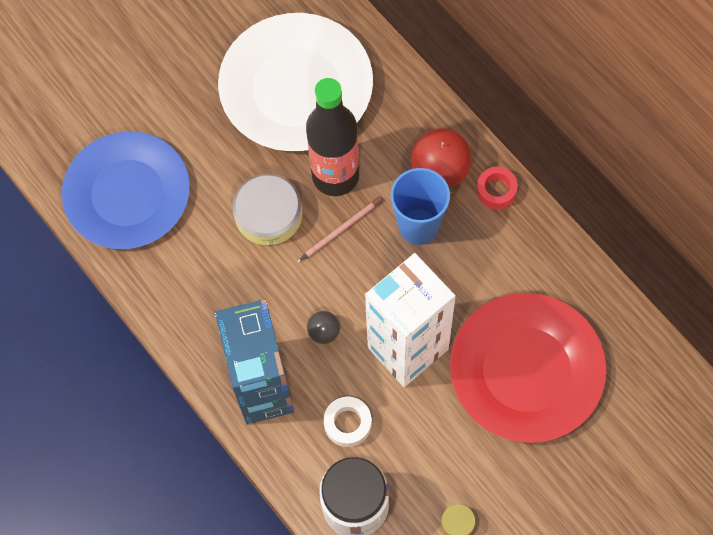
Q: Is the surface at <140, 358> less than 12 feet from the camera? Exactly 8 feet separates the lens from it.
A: Yep.
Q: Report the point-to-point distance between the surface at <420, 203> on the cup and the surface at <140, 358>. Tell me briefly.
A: Straight line: 3 feet.
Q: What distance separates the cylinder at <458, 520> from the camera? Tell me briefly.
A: 5 feet.
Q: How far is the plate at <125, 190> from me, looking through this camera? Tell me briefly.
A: The depth is 6 feet.
